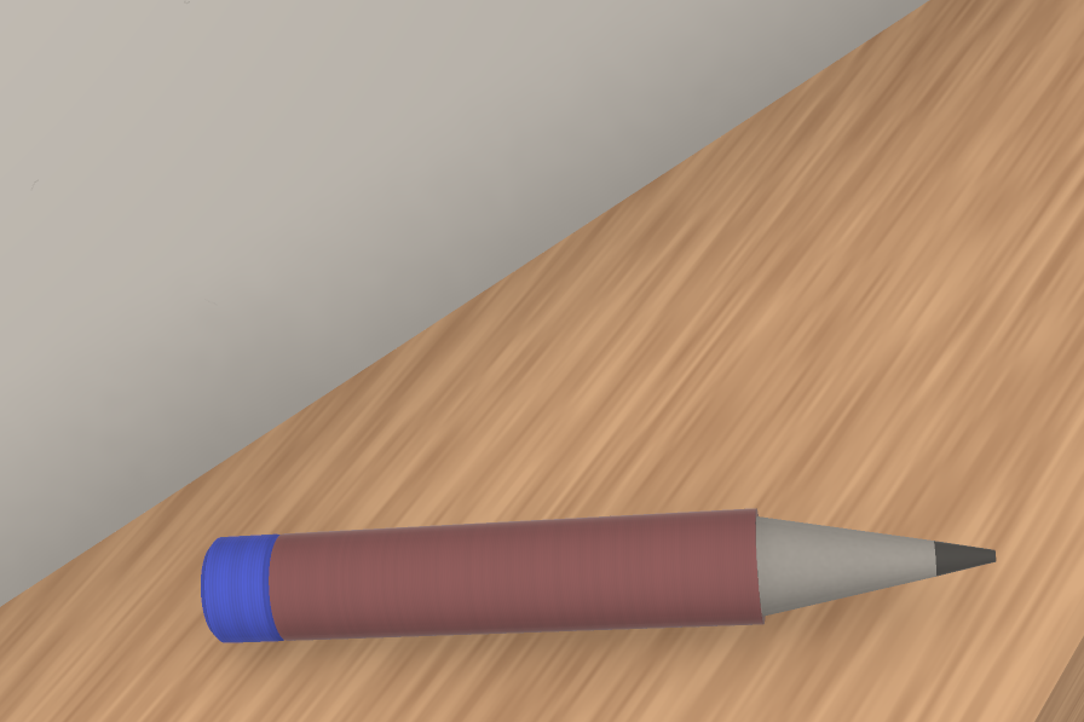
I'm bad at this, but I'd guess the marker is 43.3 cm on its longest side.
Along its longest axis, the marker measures 10.5 cm.
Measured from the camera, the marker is 23.1 cm away.
